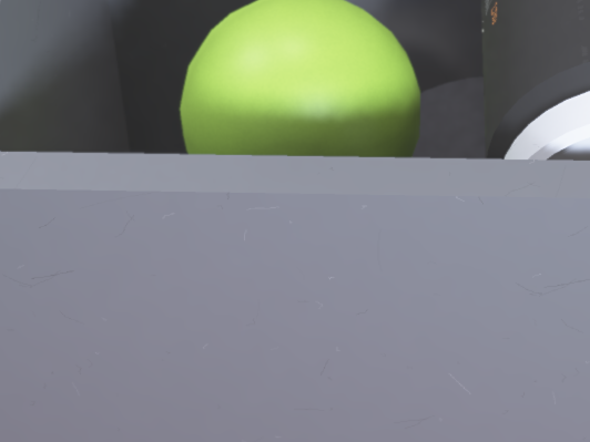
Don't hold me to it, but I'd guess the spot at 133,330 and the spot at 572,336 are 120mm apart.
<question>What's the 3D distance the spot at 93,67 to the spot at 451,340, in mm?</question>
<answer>195mm or so.</answer>
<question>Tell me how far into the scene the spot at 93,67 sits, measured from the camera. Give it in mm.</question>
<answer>It's about 519mm away.</answer>
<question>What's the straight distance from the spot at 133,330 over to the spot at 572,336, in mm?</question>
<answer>Somewhere around 104mm.</answer>
